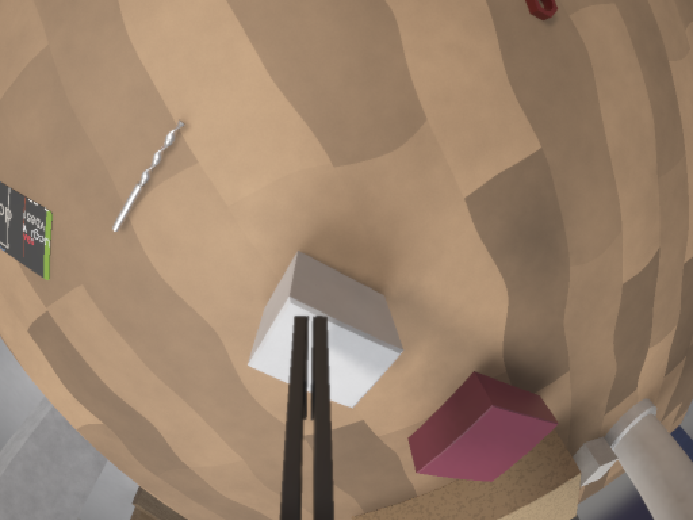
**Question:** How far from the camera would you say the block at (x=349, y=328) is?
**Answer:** Approx. 12.4 cm

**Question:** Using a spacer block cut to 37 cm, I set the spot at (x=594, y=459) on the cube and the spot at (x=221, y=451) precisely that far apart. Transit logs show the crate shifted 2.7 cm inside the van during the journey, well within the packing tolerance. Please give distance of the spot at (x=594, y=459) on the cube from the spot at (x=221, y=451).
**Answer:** 37 cm

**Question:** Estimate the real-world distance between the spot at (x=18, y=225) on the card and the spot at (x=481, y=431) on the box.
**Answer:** Approx. 31.7 cm

